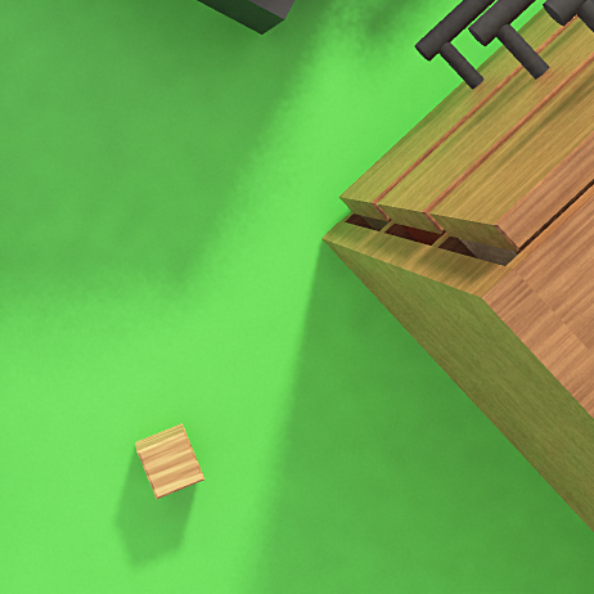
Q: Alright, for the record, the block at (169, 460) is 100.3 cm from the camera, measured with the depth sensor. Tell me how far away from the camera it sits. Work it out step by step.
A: Distance from the camera: about 100.3 cm (your figure)
Answer: 100.3 cm
